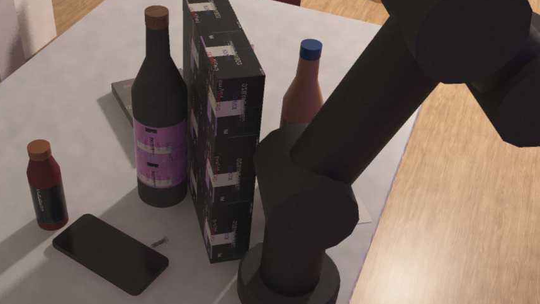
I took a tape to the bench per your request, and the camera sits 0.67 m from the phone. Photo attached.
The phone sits 0.67 m from the camera.
